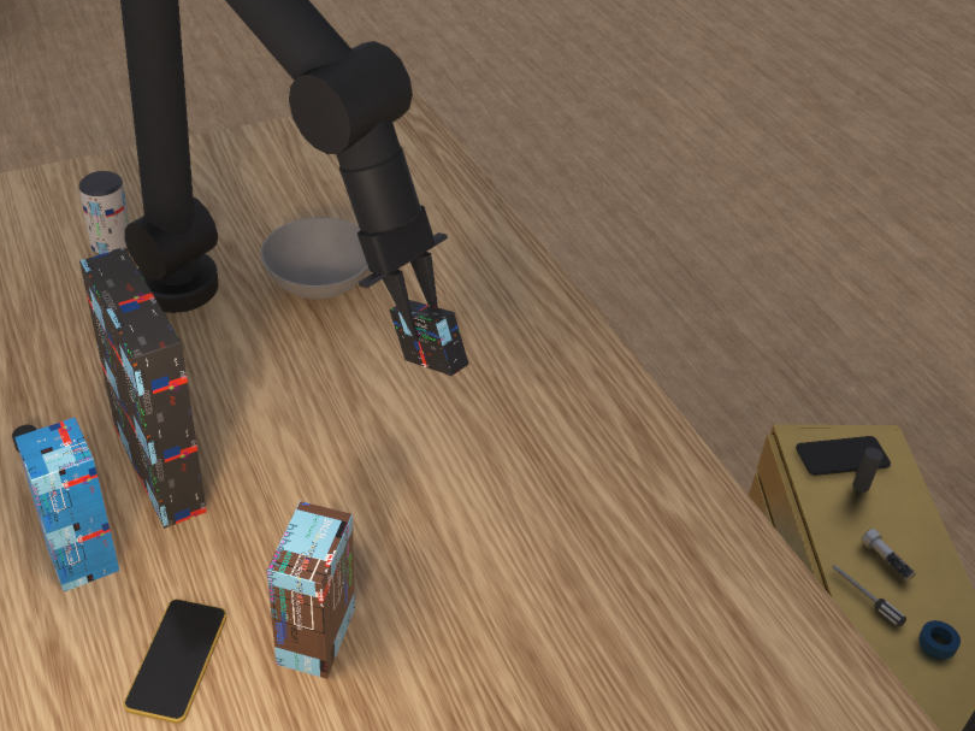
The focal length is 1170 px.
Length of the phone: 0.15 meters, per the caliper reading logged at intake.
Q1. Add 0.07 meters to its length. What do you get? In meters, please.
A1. 0.22 meters

